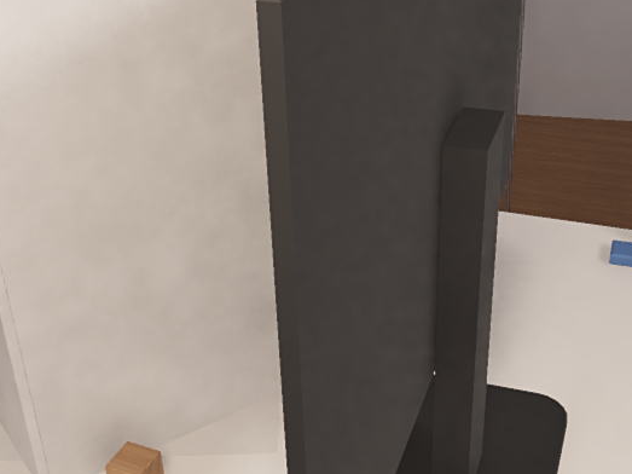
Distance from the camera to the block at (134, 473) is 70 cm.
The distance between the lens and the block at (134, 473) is 70 cm.
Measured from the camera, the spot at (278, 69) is 30.8 cm away.
